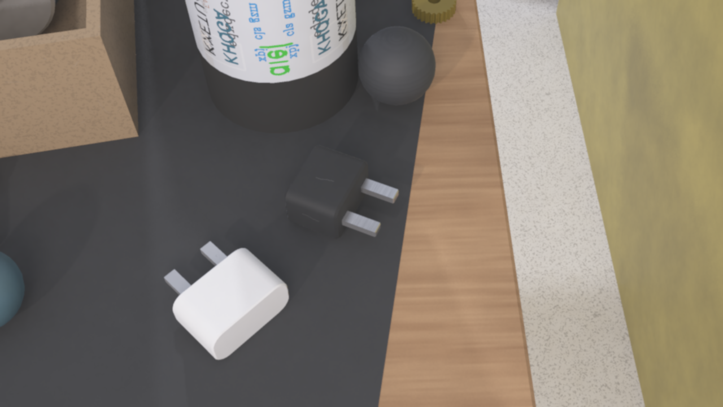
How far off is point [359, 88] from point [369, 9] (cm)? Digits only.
6.7
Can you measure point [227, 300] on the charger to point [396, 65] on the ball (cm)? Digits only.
15.3
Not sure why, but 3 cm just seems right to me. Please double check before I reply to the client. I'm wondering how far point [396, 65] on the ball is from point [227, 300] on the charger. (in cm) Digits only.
15.3
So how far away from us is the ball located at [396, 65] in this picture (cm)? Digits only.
44.2
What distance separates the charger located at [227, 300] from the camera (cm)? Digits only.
37.9
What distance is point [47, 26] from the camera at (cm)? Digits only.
49.9
